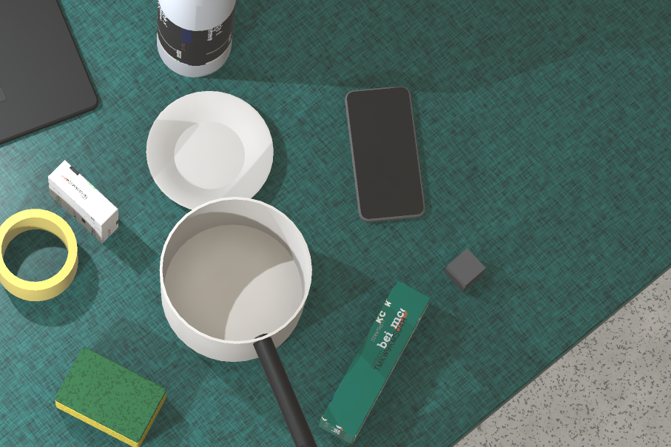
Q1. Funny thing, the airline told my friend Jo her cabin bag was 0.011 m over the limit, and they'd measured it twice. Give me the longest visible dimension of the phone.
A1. It's 0.16 m long.

